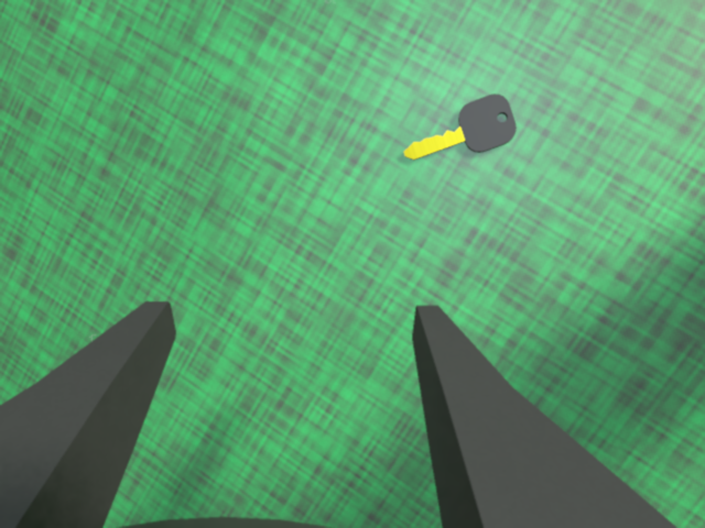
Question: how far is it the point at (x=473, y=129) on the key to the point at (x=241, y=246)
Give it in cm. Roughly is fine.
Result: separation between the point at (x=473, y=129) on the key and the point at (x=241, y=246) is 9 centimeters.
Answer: No need to estimate: it's 9 centimeters.

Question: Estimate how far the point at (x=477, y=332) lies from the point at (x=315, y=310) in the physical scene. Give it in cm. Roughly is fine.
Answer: Straight line: 6 centimeters.

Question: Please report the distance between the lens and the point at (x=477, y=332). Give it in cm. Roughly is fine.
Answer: Depth: 16 centimeters.

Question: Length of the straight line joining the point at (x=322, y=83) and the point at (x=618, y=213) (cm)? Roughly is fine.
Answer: I get 11 centimeters.

